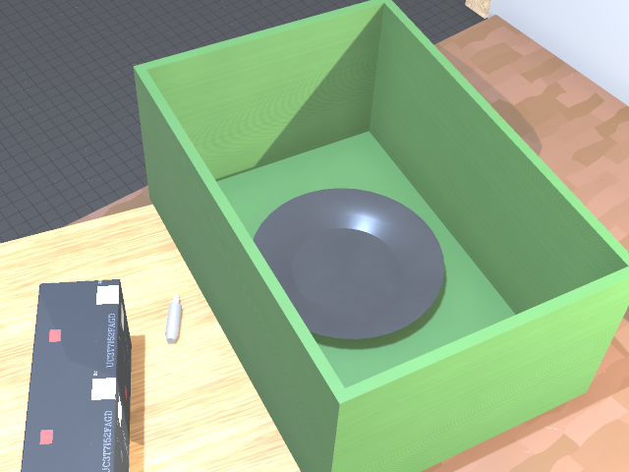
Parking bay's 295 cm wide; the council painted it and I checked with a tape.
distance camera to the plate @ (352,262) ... 92 cm
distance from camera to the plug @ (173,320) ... 86 cm
